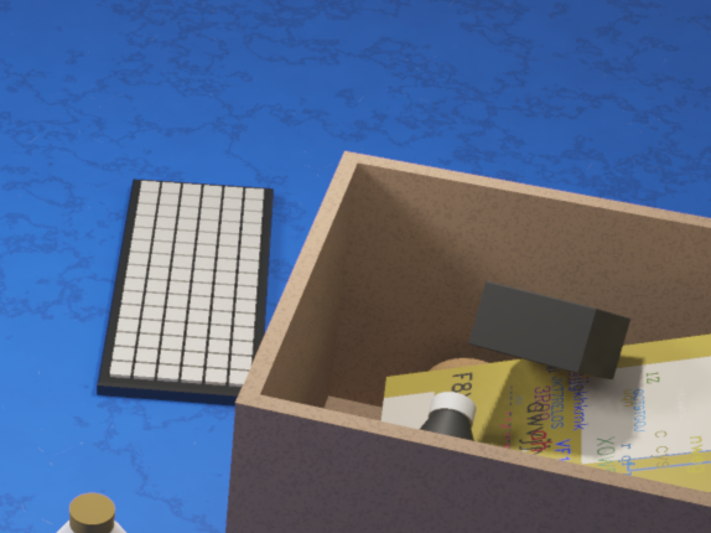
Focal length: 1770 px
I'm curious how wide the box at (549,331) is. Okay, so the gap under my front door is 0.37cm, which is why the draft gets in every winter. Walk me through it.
Depth ~ 114.2 cm
Edges: (541, 362), (558, 299)
Apparent size = sqrt((558 - 541)**2 + (362 - 299)**2) = 65 px
True size = depth * apparent size / focal length = 114.2 * 65 / 1770 = 4.2 cm
